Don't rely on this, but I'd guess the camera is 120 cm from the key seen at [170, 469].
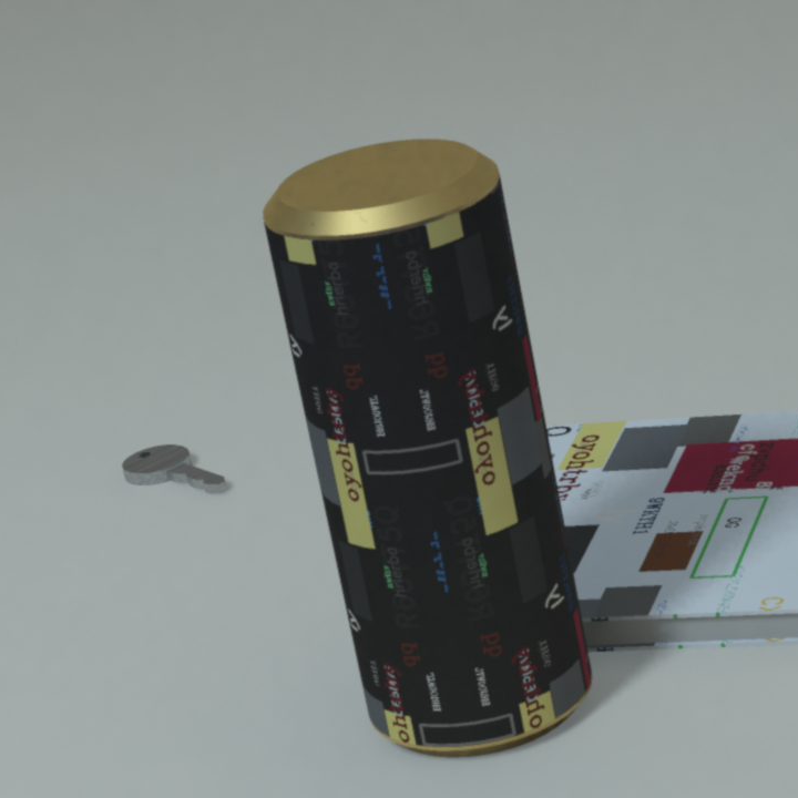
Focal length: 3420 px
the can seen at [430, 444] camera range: 75 cm
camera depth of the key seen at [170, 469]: 97 cm
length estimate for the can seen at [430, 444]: 14 cm
